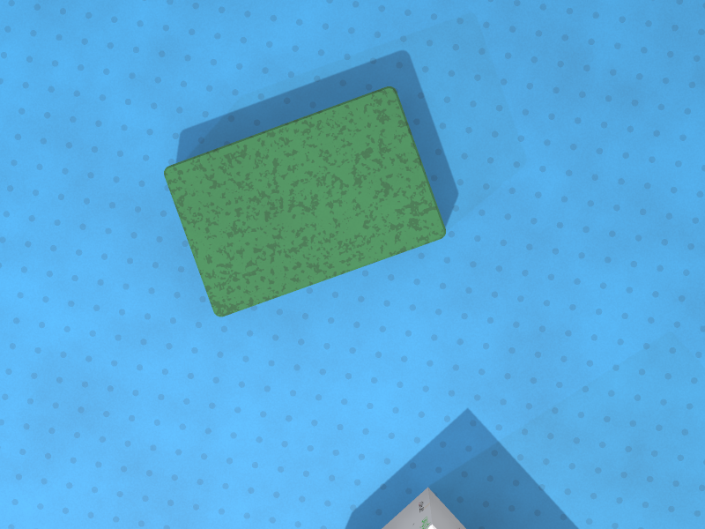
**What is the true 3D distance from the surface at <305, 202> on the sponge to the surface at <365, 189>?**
2.7cm

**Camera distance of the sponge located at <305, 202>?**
57.2cm

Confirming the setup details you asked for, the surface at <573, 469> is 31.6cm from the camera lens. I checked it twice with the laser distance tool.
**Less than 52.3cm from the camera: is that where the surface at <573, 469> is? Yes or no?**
Yes

